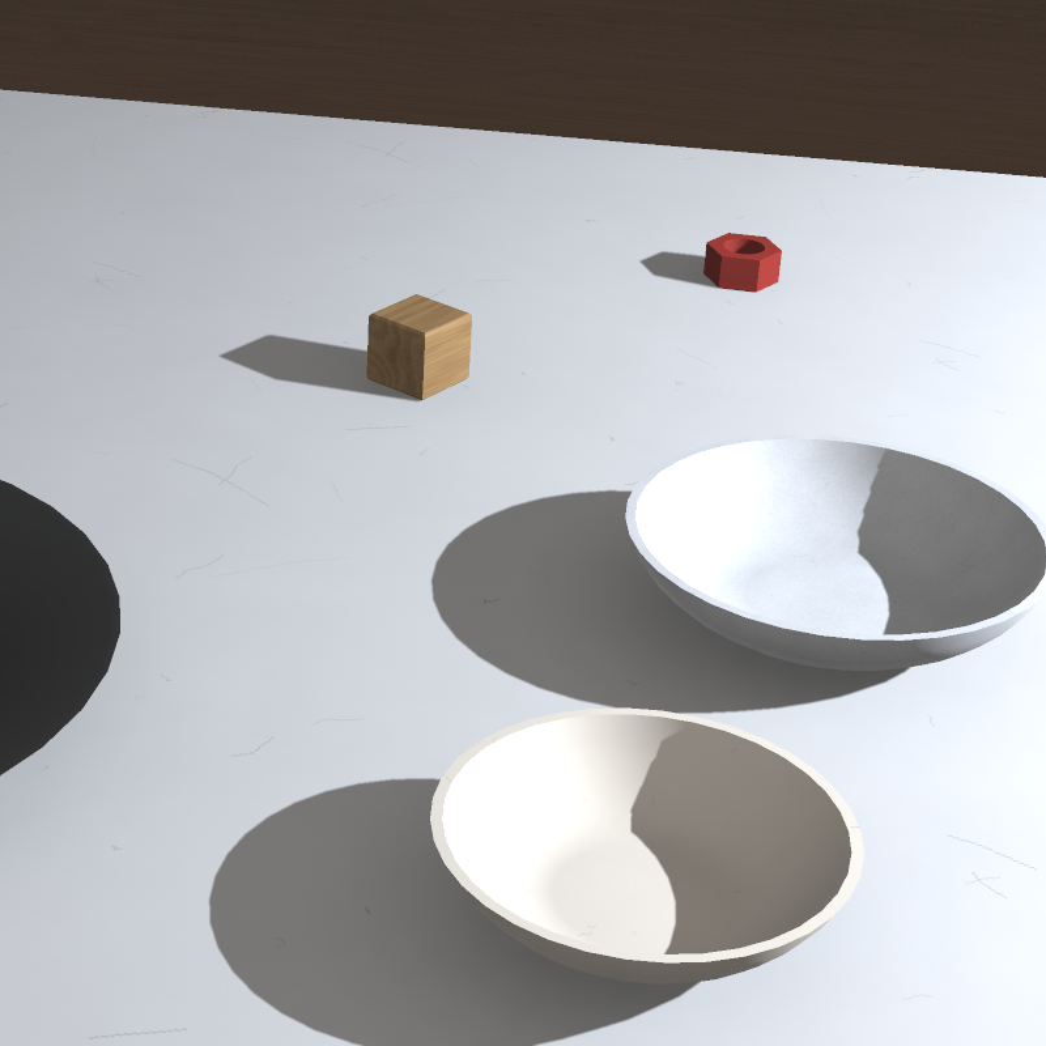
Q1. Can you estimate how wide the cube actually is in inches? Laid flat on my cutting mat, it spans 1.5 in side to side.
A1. 1.5 in.

